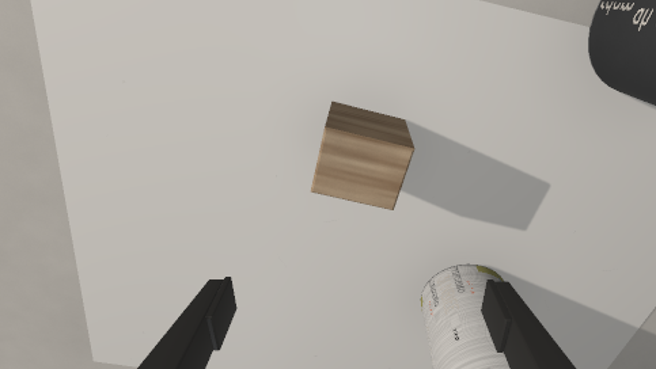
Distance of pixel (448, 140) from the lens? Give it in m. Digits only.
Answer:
0.227
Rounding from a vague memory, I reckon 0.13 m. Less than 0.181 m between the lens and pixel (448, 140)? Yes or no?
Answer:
No
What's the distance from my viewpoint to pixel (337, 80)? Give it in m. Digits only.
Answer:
0.217
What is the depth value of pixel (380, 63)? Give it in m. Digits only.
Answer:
0.21
